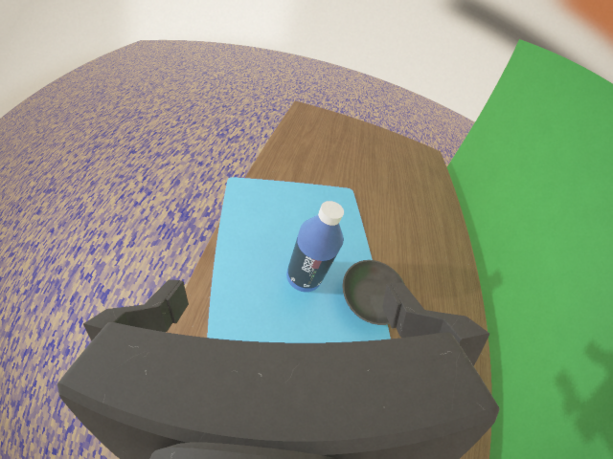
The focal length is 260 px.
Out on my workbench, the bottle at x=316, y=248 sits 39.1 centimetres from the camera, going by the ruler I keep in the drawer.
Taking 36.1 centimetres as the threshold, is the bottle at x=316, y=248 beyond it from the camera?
Yes
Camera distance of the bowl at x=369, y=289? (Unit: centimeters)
Roughly 52.7 centimetres
